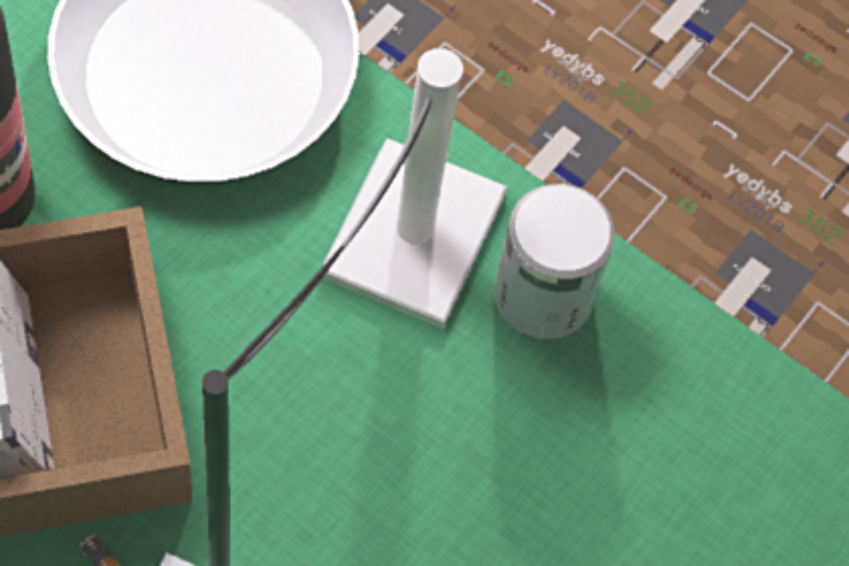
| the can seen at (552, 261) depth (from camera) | 1.43 metres. |
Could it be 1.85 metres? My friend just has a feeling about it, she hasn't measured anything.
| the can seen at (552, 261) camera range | 1.43 metres. |
